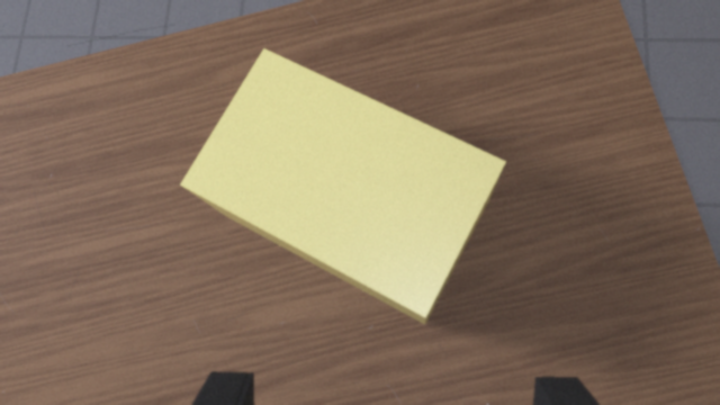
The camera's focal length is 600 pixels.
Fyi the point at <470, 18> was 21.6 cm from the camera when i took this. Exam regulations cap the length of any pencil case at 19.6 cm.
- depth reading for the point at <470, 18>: 21.6 cm
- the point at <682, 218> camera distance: 19.1 cm
